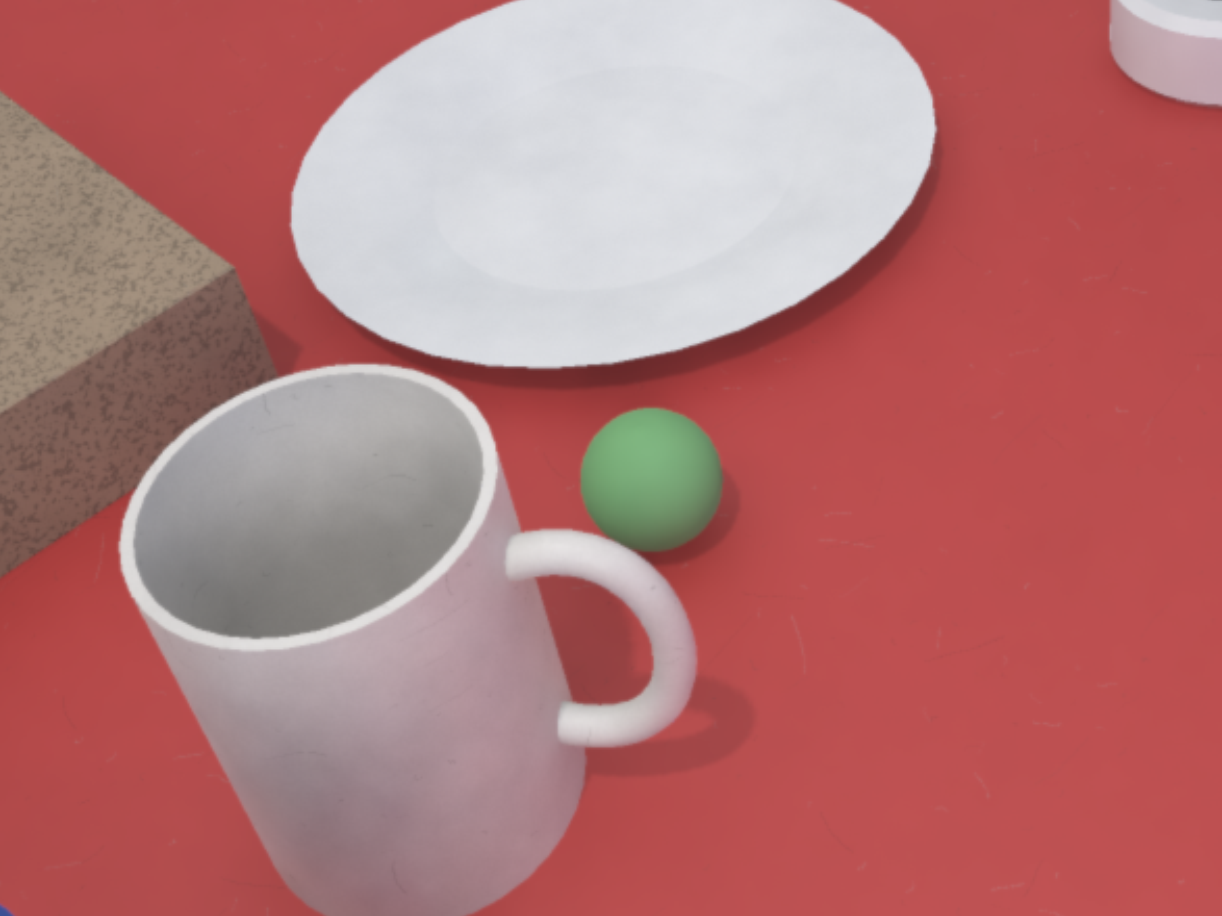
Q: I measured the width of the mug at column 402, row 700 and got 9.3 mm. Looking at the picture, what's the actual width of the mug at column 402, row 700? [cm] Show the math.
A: 9.3 mm can't be right, so I'll go by the picture.
Depth ≈ 39.6 cm
Endpoints: (234, 786), (507, 489)
Apparent size = √((507 − 234)² + (786 − 489)²) = 403 px
Focal length ≈ 1800 px
Actual size = depth × apparent size / focal length = 39.6 × 403 / 1800 = 8.9 cm
